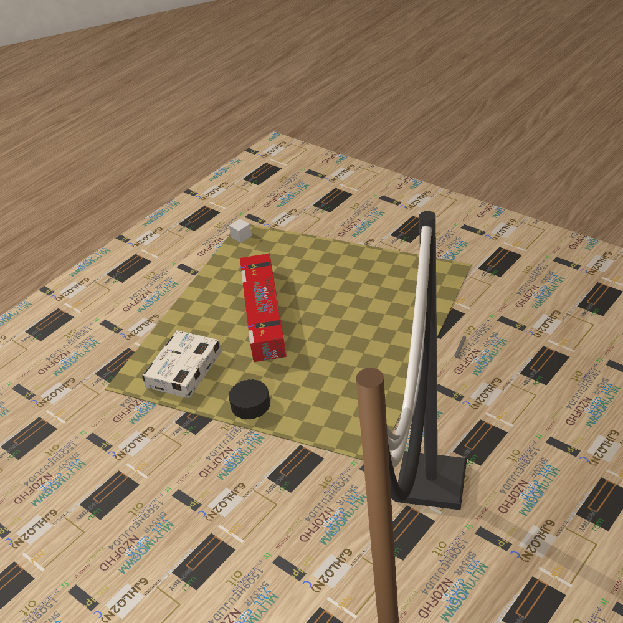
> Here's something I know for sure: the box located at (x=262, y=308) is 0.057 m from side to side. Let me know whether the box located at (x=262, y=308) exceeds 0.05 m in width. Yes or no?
yes
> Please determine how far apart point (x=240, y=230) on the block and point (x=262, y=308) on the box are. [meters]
0.279
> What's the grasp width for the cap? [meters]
0.064
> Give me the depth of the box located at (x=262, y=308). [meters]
1.631
